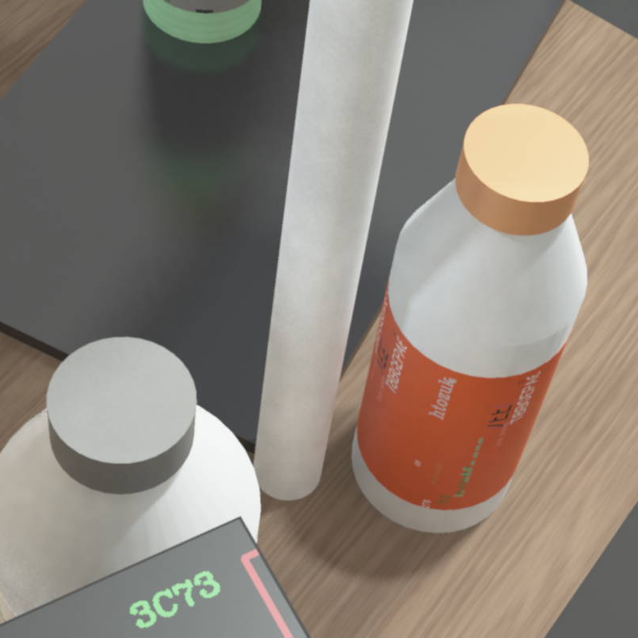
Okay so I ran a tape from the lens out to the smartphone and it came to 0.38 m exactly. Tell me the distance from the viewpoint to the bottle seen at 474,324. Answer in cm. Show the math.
True size ~ 4.9 cm
Edge pixels: (384, 297), (567, 339)
Apparent size = sqrt((567 - 384)**2 + (339 - 297)**2) = 188 px
Focal length ~ 1610 px
Distance = focal length * true size / apparent size = 1610 * 4.9 / 188 = 42.0 cm
